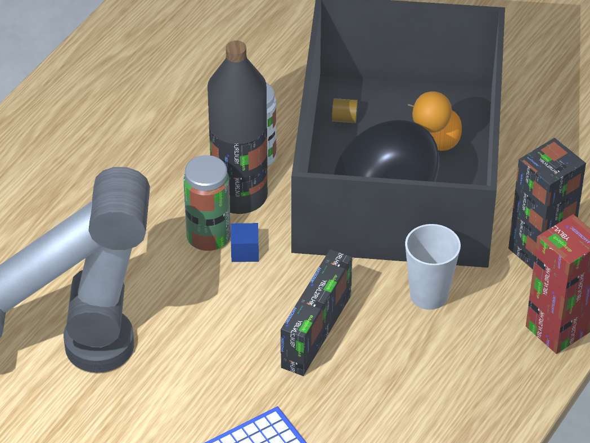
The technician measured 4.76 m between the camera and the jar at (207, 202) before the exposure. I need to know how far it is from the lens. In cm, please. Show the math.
Distance from the camera = 476.0 cm, as given
There's nothing to calculate: the depth is 476.0 cm.
